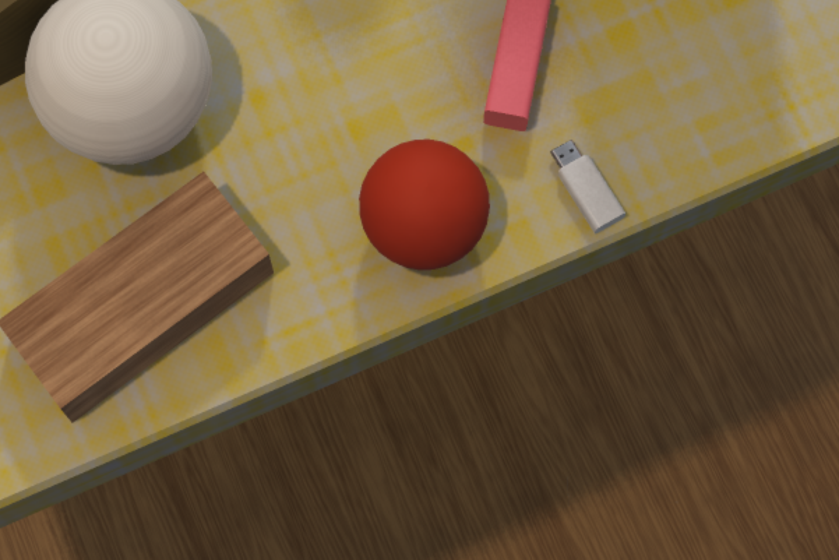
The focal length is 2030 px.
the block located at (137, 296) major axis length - 76mm
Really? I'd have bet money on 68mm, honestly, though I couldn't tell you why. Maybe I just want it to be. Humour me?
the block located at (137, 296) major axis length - 76mm
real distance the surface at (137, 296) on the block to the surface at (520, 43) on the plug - 144mm
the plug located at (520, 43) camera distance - 641mm
